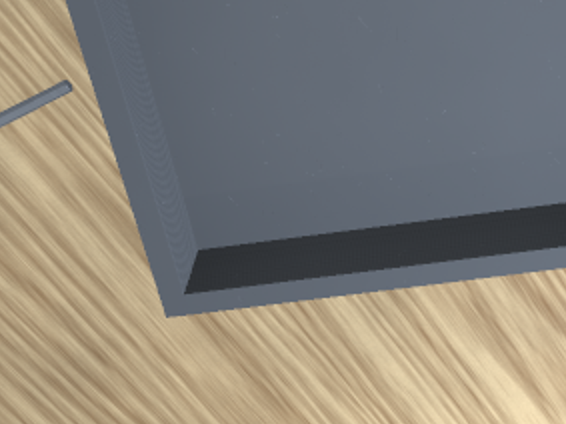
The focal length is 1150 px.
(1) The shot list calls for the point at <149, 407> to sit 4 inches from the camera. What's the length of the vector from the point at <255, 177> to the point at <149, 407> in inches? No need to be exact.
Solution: 4 inches.
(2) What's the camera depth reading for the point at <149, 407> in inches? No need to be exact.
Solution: 16 inches.
